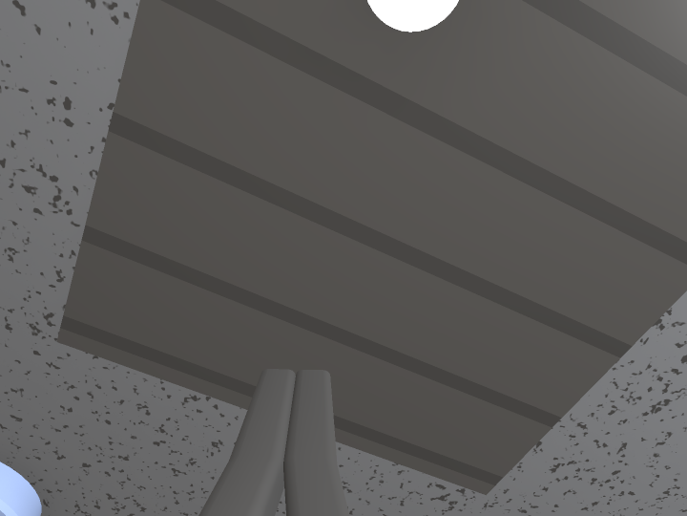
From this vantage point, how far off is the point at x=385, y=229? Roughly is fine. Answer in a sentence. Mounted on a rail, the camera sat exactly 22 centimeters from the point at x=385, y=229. The depth of the point at x=385, y=229 is 22 centimeters.
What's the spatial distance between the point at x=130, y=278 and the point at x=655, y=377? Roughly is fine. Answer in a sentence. The distance from the point at x=130, y=278 to the point at x=655, y=377 is 27 centimeters.
